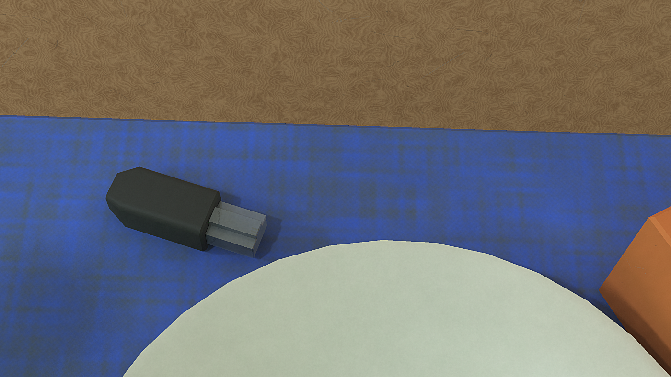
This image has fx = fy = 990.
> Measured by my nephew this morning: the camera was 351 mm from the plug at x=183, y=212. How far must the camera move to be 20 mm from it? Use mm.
331 mm
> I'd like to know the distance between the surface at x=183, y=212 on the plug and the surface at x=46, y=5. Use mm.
approx. 666 mm
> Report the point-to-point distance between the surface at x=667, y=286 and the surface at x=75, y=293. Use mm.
approx. 202 mm
